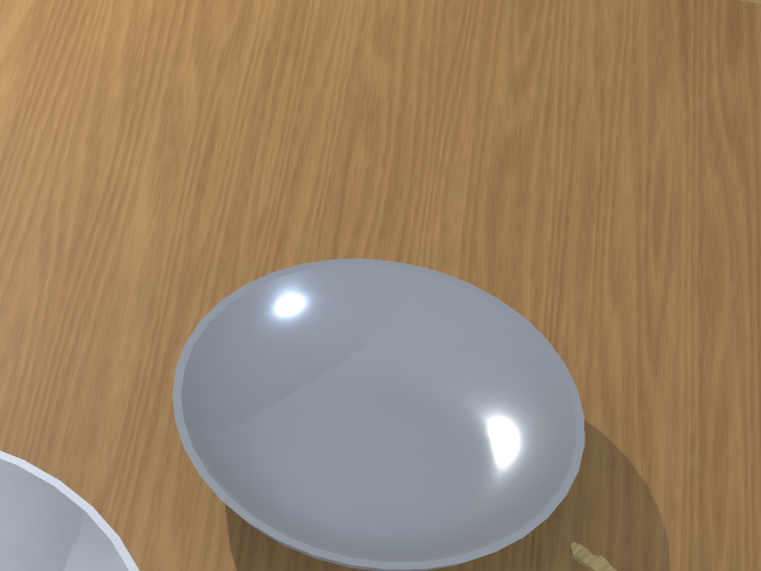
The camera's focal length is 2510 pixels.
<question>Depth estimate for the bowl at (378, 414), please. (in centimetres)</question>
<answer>88.6</answer>
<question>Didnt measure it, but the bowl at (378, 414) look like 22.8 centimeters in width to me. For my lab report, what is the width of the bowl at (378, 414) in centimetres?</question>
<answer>14</answer>
